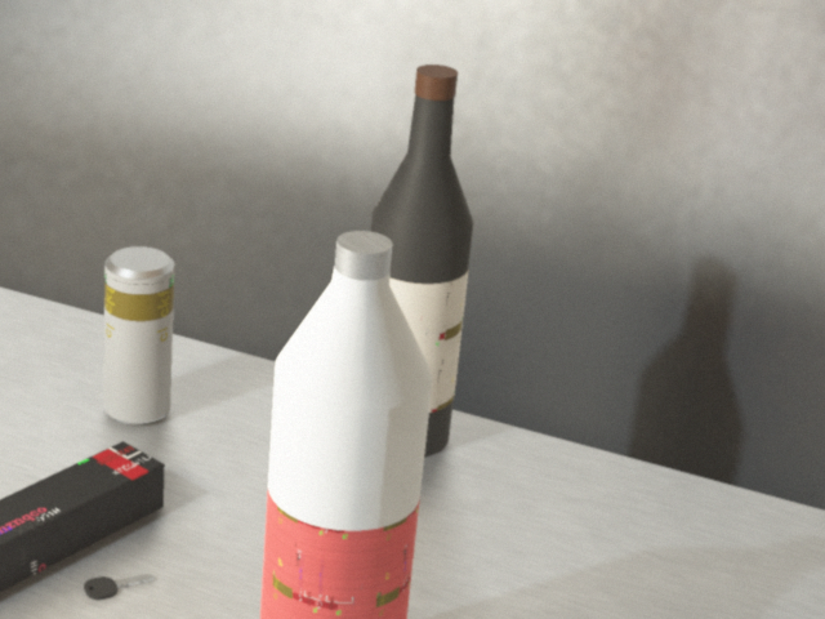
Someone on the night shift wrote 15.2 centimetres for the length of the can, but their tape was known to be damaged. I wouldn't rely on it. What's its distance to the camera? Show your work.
Physical size ≈ 14.0 cm
Edges: (137, 424), (139, 247)
Apparent size = √((139 − 137)² + (424 − 247)²) = 177 px
Focal length ≈ 1710 px
Distance = focal length × physical size / apparent size = 1710 × 14.0 / 177 = 135.3 cm
